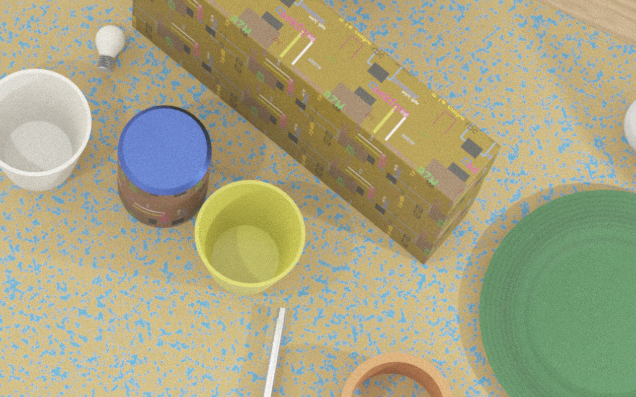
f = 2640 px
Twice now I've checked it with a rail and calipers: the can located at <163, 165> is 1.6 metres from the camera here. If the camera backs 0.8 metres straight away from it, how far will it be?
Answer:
It works out to 2.4 metres.
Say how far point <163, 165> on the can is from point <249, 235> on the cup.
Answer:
0.1 metres
